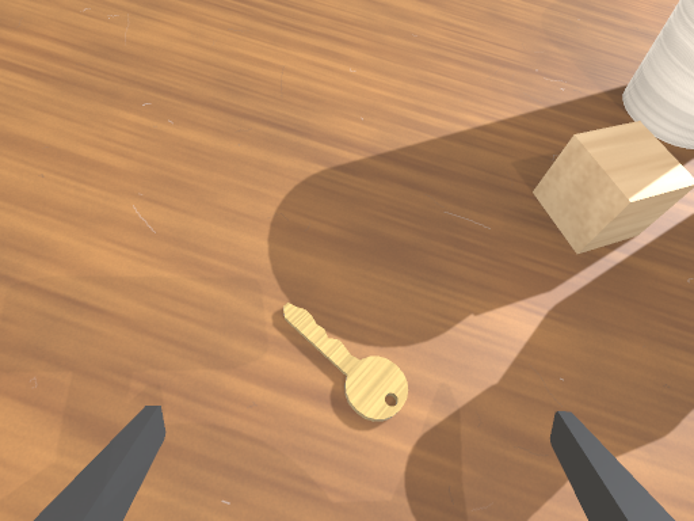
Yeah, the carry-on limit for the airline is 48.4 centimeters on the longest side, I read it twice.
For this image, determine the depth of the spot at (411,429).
around 13.6 centimeters

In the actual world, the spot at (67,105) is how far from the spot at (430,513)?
around 19.8 centimeters

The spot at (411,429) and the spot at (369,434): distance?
around 1.3 centimeters

